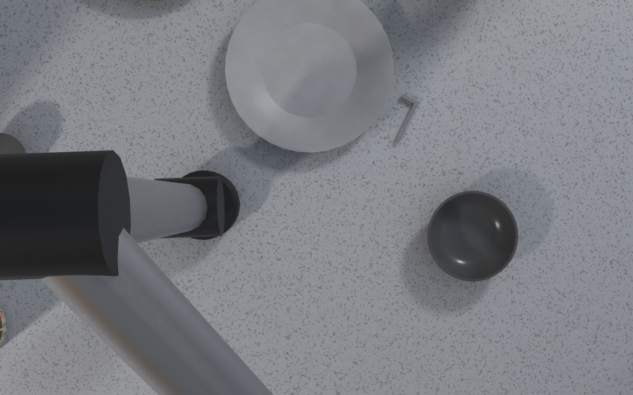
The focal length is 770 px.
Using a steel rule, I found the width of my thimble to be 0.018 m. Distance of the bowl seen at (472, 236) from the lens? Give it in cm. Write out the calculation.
Actual size: about 10.5 cm
Edges: (440, 204), (504, 268)
Size in the image = sqrt((504 - 440)^2 + (268 - 204)^2) = 91 px
Depth = focal length * actual size / size in the image = 770 * 10.5 / 91 = 88.8 cm
